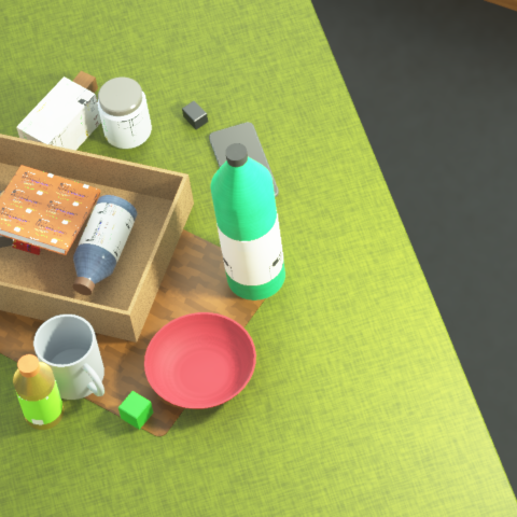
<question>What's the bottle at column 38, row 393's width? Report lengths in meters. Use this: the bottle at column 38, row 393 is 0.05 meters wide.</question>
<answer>0.05 meters.</answer>
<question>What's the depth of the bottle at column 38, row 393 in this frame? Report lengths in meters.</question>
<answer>2.88 meters.</answer>
